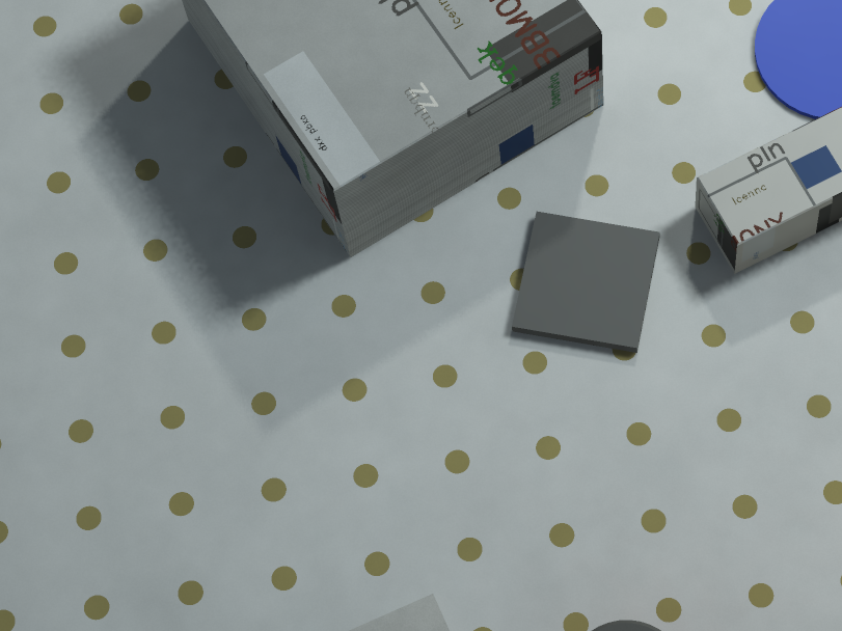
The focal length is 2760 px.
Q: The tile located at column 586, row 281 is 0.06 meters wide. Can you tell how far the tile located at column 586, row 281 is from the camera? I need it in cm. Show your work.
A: Real size ≈ 6.0 cm, as given
Edges: (523, 271), (648, 292)
Size in the image = √((648 - 523)² + (292 - 271)²) = 127 px
Distance = focal length × real size / size in the image = 2760 × 6.0 / 127 = 130.4 cm
